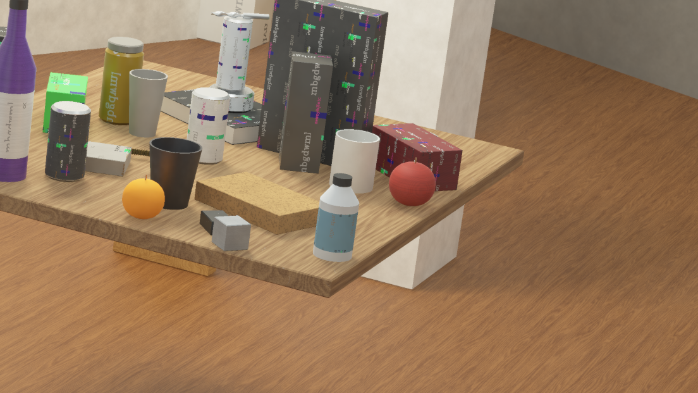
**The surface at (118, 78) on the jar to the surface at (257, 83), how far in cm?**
About 276 centimetres.

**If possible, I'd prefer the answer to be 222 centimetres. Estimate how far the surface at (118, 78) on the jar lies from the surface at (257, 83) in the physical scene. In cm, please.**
About 276 centimetres.

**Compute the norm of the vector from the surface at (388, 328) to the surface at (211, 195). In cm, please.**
About 137 centimetres.

